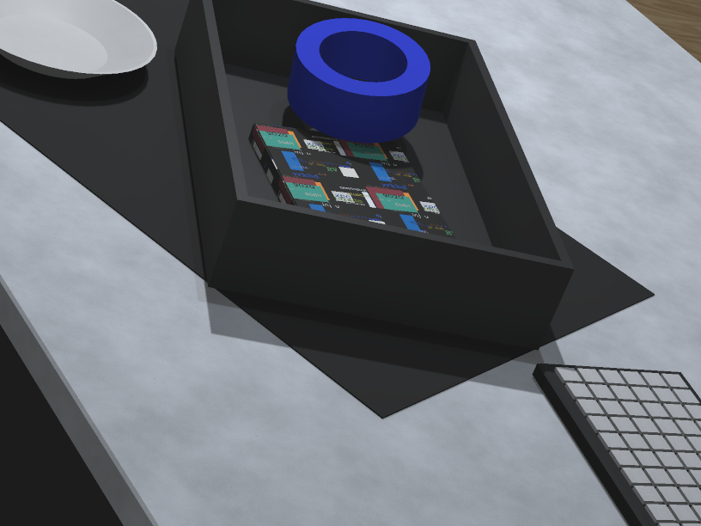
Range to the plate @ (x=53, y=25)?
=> about 163 cm
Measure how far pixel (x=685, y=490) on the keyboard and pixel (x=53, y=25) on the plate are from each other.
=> about 69 cm
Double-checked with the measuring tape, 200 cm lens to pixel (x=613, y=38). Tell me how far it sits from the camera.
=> 200 cm
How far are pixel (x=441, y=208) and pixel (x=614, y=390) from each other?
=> about 25 cm
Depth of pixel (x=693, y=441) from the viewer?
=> about 133 cm
